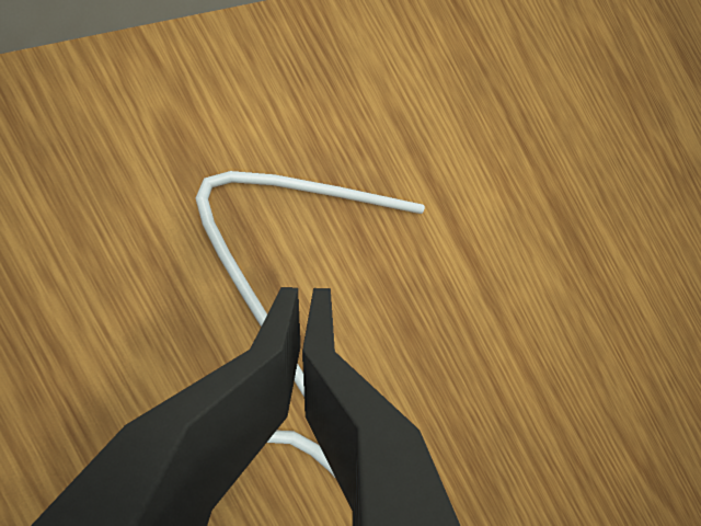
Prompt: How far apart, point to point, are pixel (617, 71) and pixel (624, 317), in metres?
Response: 0.249 m

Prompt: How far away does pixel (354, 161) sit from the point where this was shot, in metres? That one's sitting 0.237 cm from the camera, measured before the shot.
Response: 0.237 cm can't be right. It looks like about 0.237 m.

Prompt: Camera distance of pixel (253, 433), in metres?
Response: 0.066 m

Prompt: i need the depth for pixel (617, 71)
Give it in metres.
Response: 0.339 m

